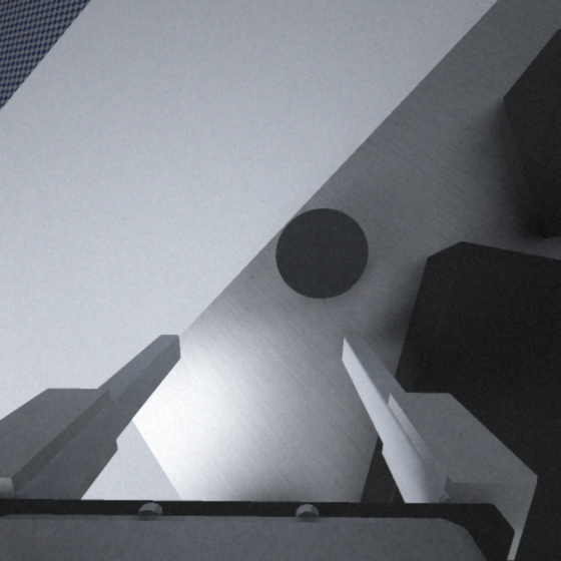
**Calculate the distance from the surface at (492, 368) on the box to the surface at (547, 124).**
132 mm

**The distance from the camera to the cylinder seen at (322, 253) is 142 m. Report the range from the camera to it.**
That 142 m doesn't fit this picture. I'd estimate 142 mm.

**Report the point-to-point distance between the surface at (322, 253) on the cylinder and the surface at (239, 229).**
78 mm

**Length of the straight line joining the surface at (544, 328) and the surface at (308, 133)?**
180 mm

